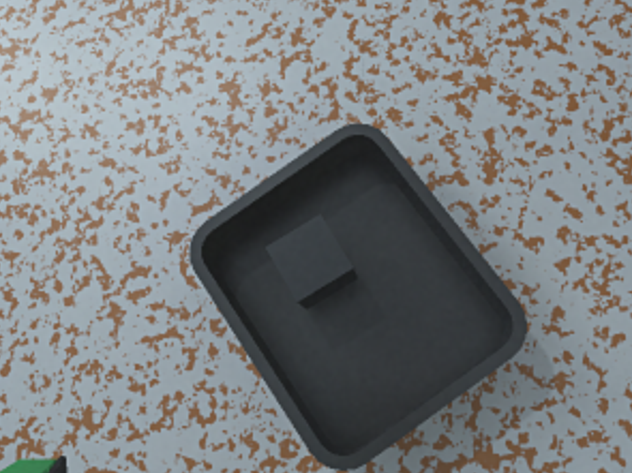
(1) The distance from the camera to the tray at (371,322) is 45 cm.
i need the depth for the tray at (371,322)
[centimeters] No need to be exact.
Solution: 45 cm
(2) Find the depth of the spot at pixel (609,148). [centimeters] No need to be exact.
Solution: 46 cm
